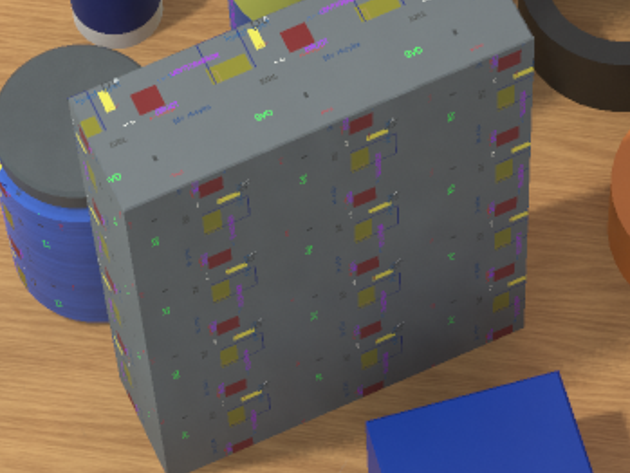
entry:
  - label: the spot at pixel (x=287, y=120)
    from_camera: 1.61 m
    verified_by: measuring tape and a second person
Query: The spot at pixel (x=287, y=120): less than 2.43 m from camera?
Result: Yep
